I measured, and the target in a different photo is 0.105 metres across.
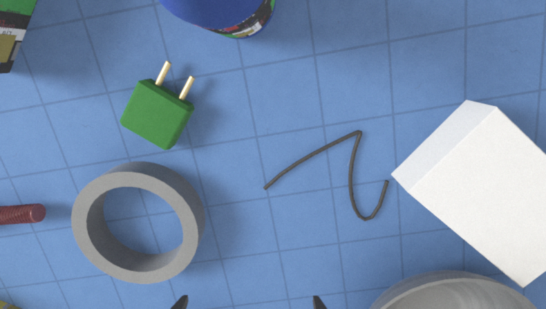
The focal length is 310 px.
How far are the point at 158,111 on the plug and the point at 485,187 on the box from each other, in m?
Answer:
0.232 metres
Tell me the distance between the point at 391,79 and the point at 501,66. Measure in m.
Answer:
0.077 metres
